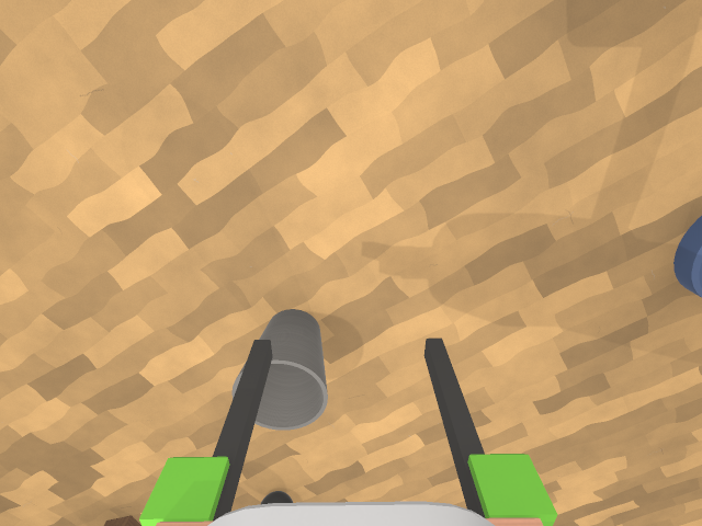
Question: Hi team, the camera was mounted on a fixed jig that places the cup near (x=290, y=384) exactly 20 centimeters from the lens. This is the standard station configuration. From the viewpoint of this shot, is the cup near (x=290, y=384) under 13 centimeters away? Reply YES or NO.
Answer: NO.

